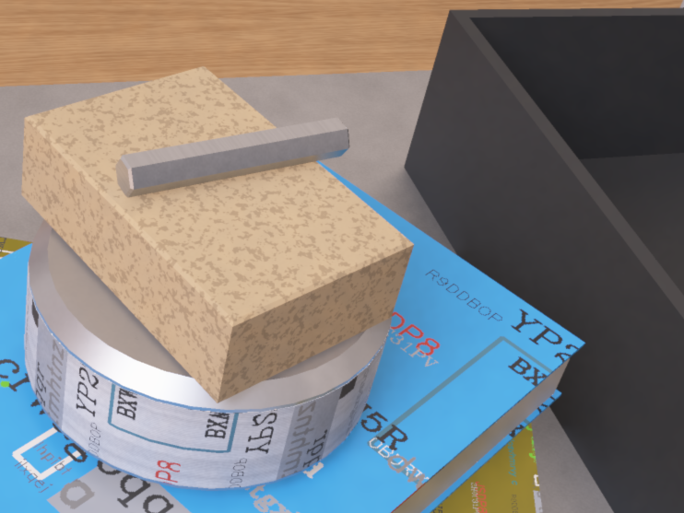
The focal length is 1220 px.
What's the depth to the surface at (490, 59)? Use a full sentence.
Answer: The range from the camera to the surface at (490, 59) is 43.9 cm.
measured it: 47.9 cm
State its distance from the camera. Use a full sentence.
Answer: The surface at (490, 59) has a depth from the camera of 47.9 cm.
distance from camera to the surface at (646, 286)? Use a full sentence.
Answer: The surface at (646, 286) sits 39.7 cm from the camera.
